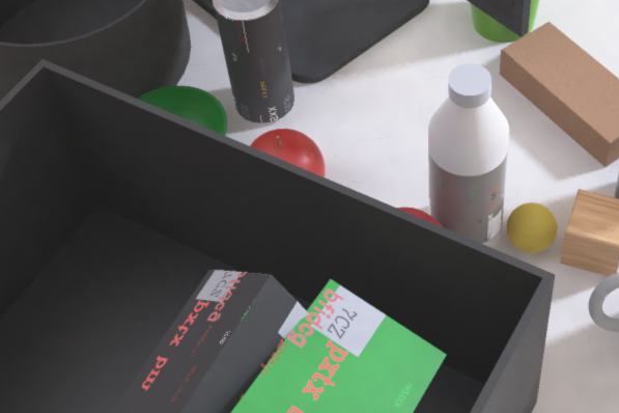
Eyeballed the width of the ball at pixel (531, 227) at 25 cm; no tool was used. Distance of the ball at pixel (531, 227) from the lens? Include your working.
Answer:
Real size ≈ 3.8 cm
Endpoints: (506, 227), (556, 227)
Apparent size = 556 - 506 = 50 px
Focal length ≈ 1140 px
Depth = focal length * real size / apparent size = 1140 * 3.8 / 50 = 86.6 cm
